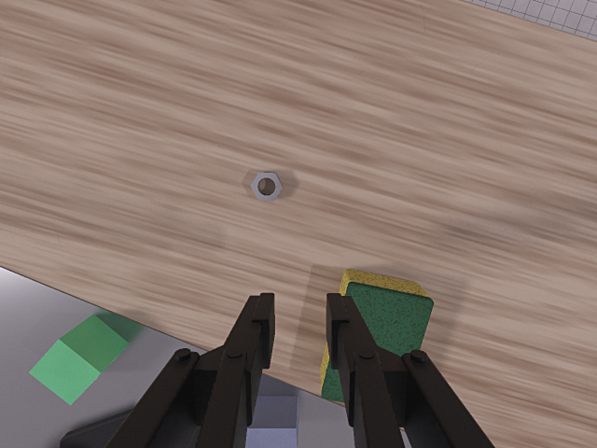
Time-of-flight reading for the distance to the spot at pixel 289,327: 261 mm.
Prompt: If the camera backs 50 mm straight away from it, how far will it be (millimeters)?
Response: 311 mm.

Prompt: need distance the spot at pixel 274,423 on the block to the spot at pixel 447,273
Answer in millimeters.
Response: Around 170 mm.

